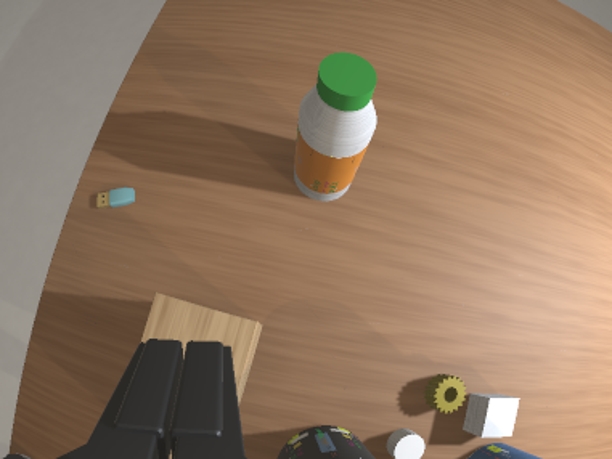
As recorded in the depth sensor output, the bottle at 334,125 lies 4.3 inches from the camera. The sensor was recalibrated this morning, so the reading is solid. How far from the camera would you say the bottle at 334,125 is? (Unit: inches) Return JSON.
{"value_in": 4.3}

